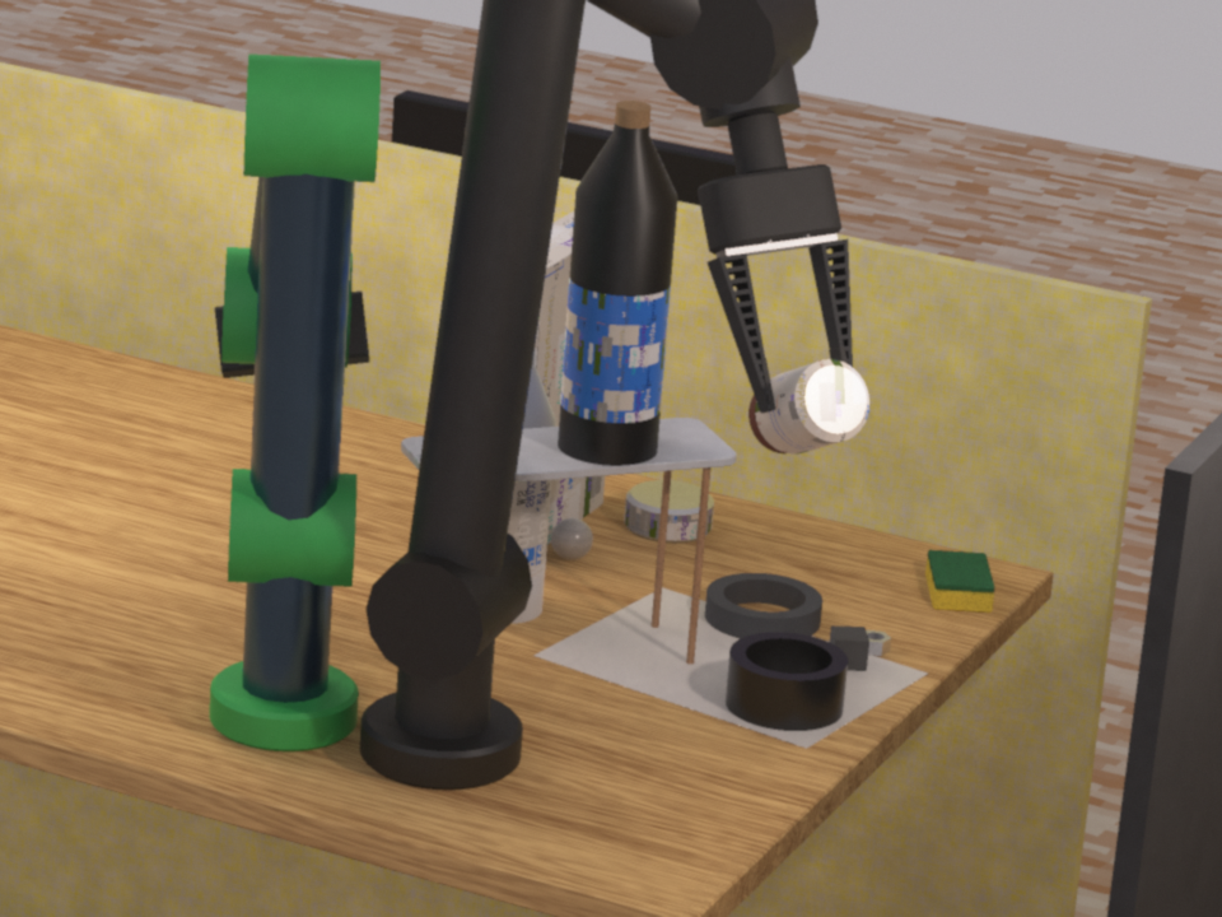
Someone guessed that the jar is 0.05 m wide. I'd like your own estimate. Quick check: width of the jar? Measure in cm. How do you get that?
Depth ≈ 312.3 cm
Opposite edges: (796, 370), (821, 446)
Size in pixels = √((821 - 796)² + (446 - 370)²) = 80 px
Focal length ≈ 4040 px
Actual size = depth × size in pixels / focal length = 312.3 × 80 / 4040 = 6.2 cm
